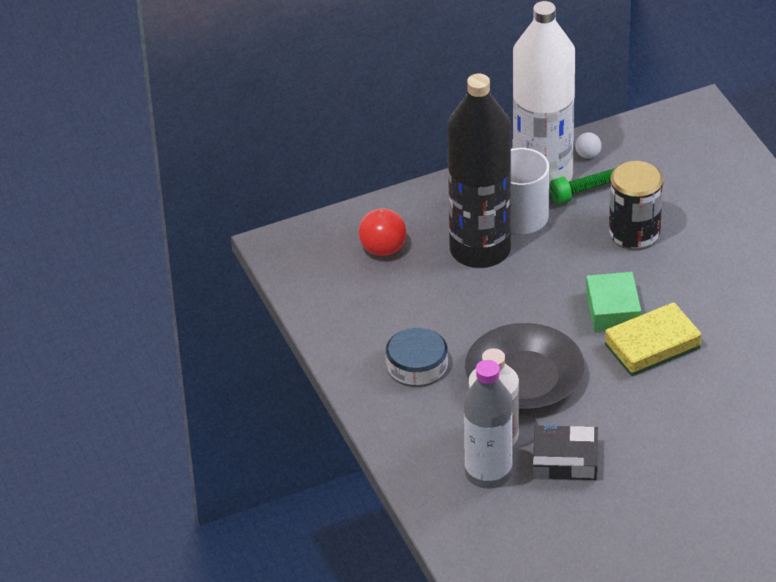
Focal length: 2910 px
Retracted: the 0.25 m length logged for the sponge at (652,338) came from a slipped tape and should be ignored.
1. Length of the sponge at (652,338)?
0.12 m
